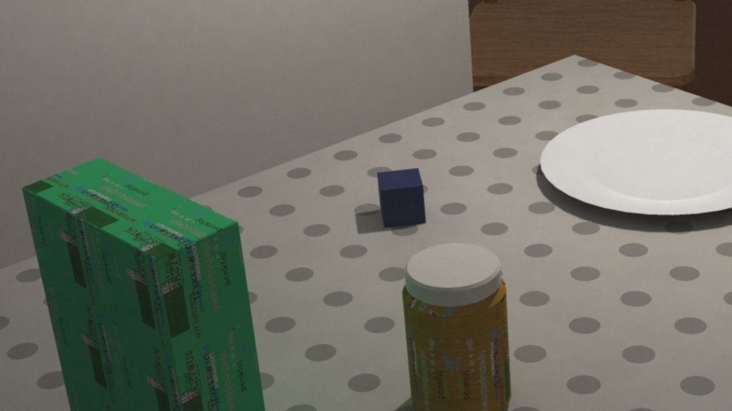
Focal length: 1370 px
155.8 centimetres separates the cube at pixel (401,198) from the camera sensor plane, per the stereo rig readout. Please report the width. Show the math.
Depth = 155.8 cm (as stated)
Endpoints: (380, 200), (423, 195)
Span in pixels = √((423 − 380)² + (200 − 195)²) = 43 px
Real span = depth × span in pixels ÷ focal length = 155.8 × 43 ÷ 1370 = 4.9 cm
